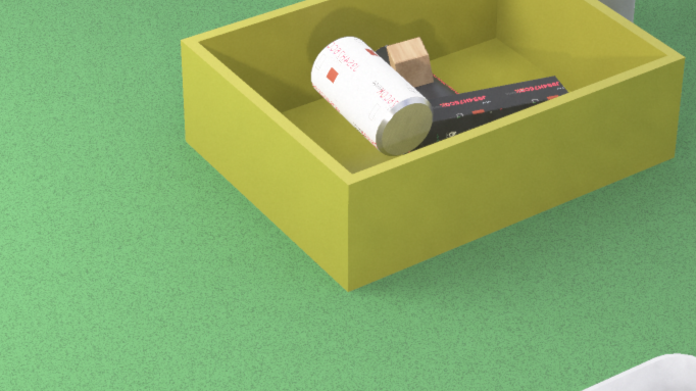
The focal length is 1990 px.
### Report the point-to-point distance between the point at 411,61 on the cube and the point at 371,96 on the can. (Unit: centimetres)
It's about 15 centimetres.

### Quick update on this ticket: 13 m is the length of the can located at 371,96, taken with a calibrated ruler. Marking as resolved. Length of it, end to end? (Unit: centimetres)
About 13 centimetres, going by the photo. Is 13 m a typo?

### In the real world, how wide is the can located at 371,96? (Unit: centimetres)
Approximately 7 centimetres.

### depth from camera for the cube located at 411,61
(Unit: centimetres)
Approximately 202 centimetres.

